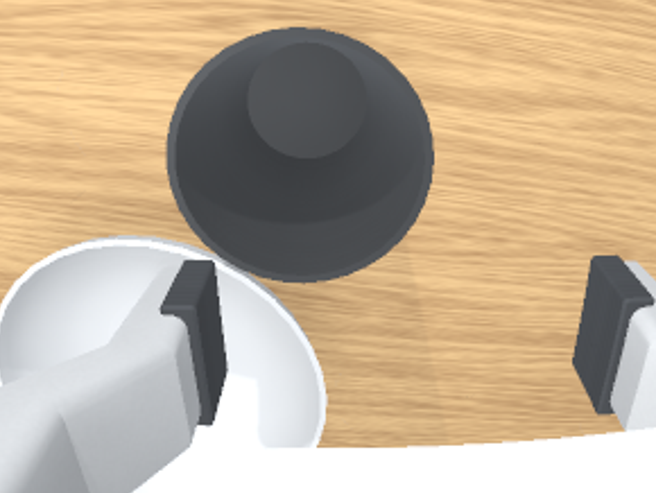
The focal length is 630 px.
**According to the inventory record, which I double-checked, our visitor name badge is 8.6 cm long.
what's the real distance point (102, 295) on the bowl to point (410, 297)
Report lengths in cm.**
17

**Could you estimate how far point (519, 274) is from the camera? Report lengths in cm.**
33

